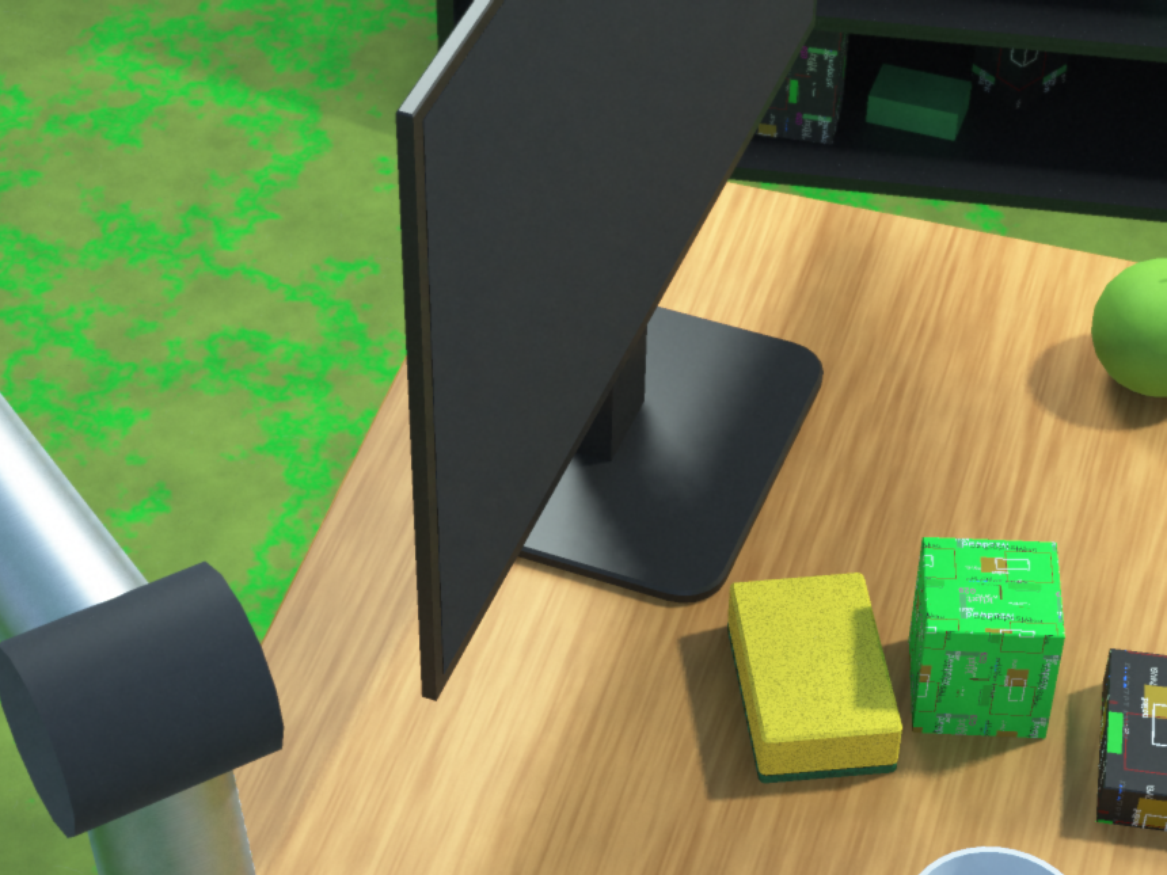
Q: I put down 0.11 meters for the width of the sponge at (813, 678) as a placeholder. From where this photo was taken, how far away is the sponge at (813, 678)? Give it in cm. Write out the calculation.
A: Real size: about 7.8 cm
Endpoints: (741, 692), (885, 662)
Apparent size = sqrt((885 - 741)^2 + (692 - 662)^2) = 147 px
Focal length: about 2960 px
Depth = focal length * real size / apparent size = 2960 * 7.8 / 147 = 157.1 cm
